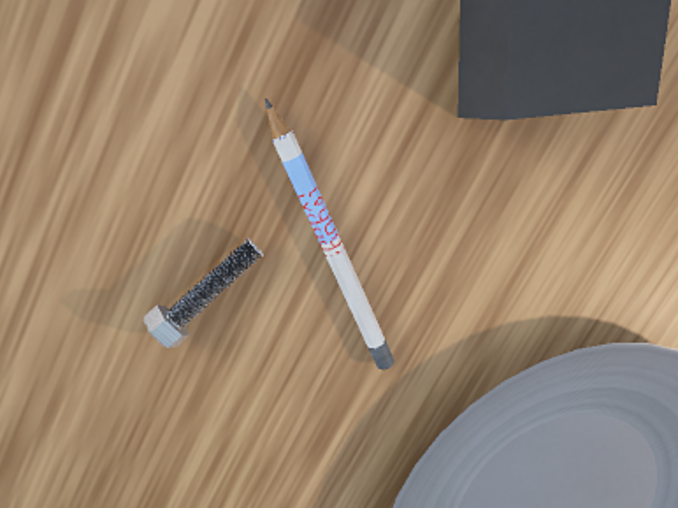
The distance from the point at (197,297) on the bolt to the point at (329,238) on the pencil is 7 cm.
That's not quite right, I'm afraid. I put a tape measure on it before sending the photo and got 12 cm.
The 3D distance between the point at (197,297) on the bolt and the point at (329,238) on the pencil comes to 12 cm.
